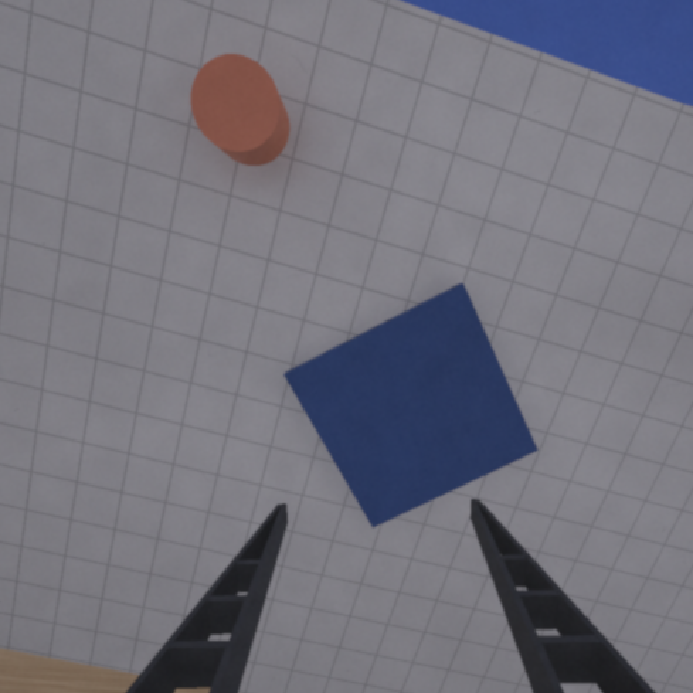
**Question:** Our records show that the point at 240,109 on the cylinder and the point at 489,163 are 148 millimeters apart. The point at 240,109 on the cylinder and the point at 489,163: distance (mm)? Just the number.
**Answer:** 148

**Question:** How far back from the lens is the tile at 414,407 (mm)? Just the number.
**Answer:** 276

